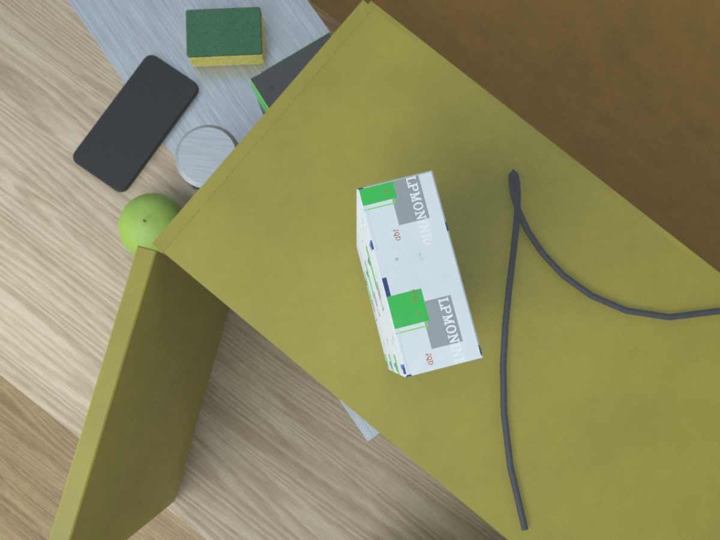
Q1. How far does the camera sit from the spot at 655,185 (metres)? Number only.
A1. 1.395

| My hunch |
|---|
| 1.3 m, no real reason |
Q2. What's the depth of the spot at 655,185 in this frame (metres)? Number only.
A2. 1.395

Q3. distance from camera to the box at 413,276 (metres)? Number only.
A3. 0.321

